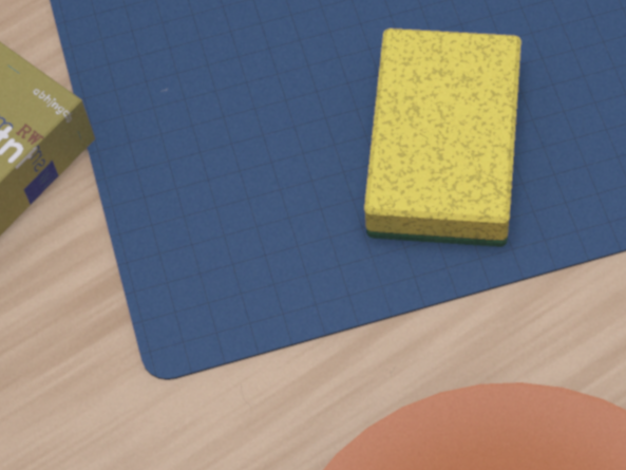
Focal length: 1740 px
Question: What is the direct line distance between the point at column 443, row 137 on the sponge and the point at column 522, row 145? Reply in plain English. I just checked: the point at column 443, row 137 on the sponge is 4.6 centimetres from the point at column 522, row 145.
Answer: A straight line from the point at column 443, row 137 on the sponge to the point at column 522, row 145 would be 4.6 centimetres long.

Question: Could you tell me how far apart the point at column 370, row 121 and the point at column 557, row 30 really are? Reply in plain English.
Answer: A string stretched from the point at column 370, row 121 to the point at column 557, row 30 would measure 10.2 centimetres.

